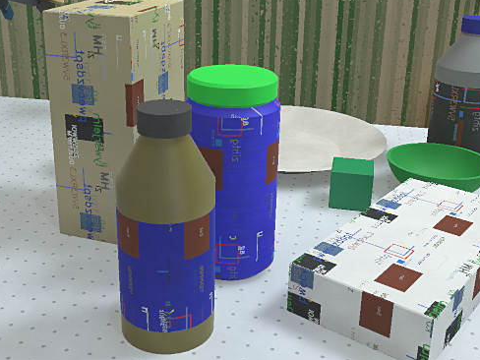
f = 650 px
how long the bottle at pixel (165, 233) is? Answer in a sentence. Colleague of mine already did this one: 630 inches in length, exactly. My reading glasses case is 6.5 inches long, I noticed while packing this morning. Roughly 5.7 inches. The 630 inches figure must have the wrong number or unit.
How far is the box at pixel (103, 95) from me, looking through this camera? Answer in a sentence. It's about 17.9 inches away.
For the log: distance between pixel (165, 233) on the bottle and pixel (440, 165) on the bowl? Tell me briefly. 14.4 inches or so.
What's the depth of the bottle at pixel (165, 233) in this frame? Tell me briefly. Roughly 13.5 inches.
